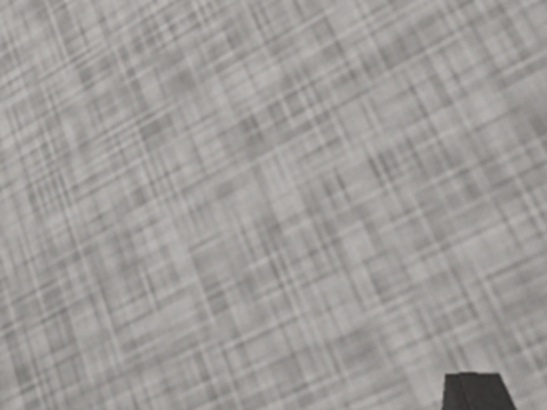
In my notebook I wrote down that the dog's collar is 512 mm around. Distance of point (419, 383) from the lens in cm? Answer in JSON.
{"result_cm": 18.2}
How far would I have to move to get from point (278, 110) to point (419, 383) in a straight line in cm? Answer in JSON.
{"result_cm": 6.9}
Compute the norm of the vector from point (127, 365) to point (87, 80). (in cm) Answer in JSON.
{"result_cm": 7.5}
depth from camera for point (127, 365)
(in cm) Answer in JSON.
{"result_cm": 20.7}
